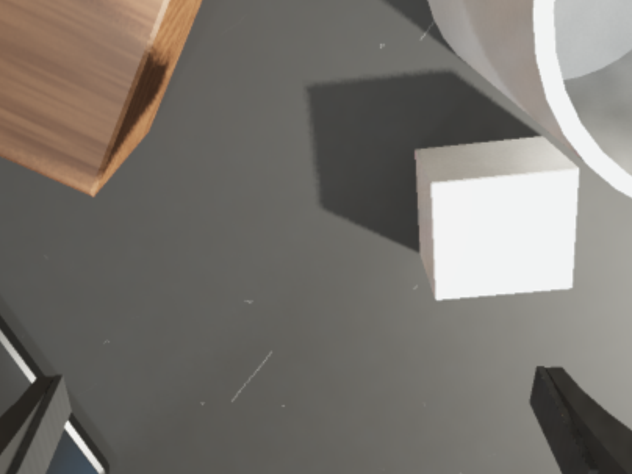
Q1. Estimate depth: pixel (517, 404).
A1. 26.4 centimeters

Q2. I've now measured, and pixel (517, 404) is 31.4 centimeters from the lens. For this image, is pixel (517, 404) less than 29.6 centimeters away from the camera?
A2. no

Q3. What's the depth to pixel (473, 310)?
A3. 29 centimeters

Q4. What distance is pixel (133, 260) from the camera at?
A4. 27.9 centimeters

